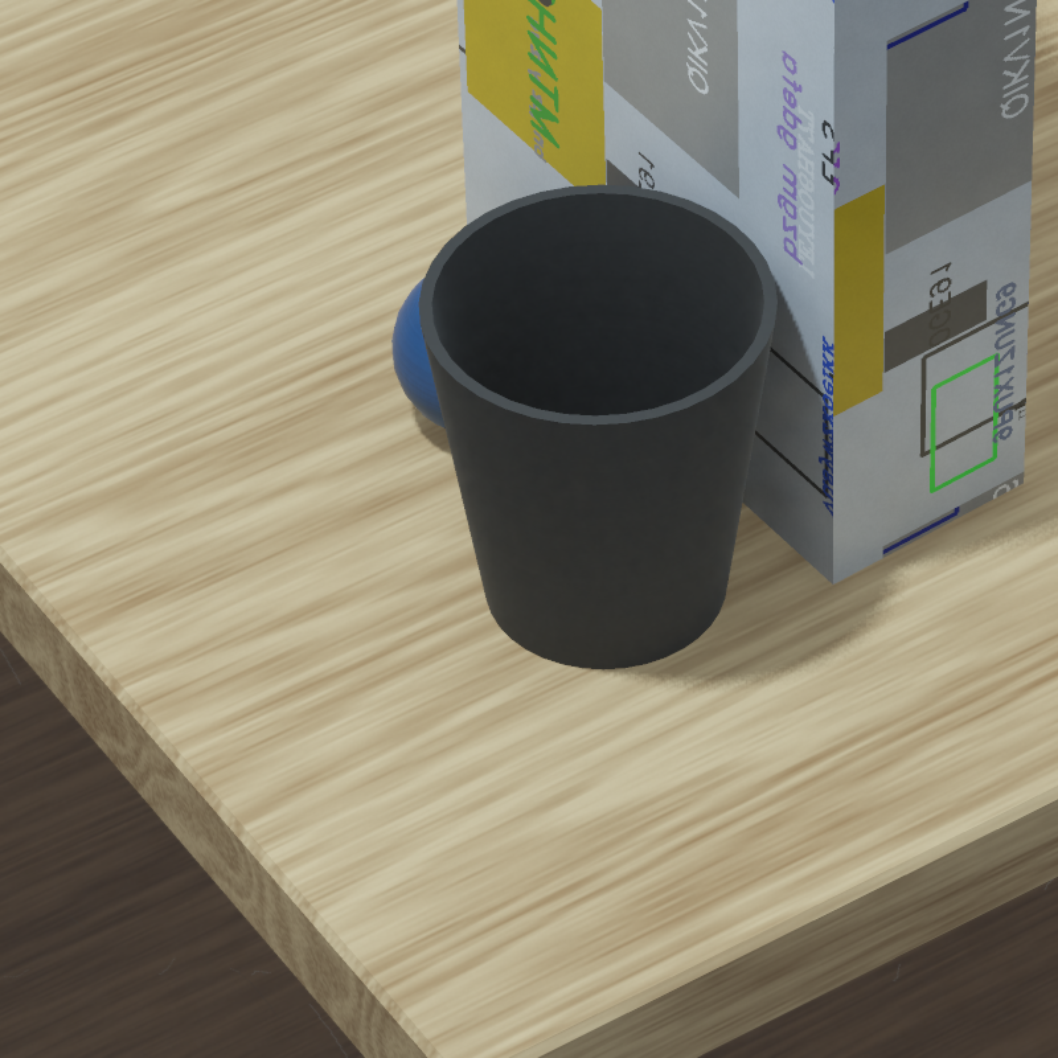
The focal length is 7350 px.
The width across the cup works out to 0.07 meters.
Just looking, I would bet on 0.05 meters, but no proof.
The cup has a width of 0.07 meters.
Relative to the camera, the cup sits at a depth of 1.72 meters.
